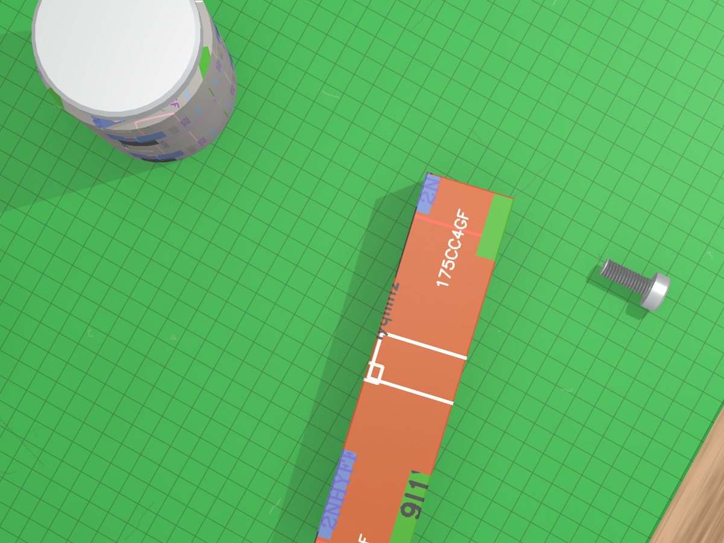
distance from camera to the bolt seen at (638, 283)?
78.5 centimetres
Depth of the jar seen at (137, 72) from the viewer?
66 centimetres
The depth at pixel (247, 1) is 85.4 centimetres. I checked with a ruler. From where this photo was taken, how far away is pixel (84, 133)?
85.1 centimetres
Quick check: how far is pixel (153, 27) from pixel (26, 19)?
18.2 centimetres
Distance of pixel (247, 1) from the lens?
85.4 centimetres
